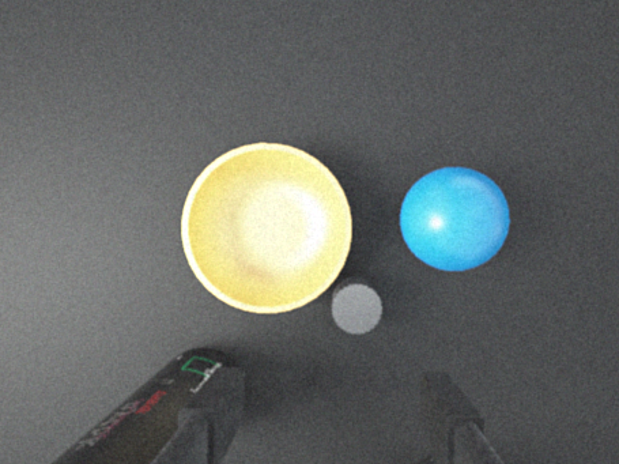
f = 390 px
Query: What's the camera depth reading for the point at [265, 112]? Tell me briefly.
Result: Along the camera's viewing axis, the point at [265, 112] is 0.242 m out.
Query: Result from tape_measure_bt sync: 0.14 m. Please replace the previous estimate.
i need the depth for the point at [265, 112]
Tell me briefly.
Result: The range from the camera to the point at [265, 112] is 0.14 m.
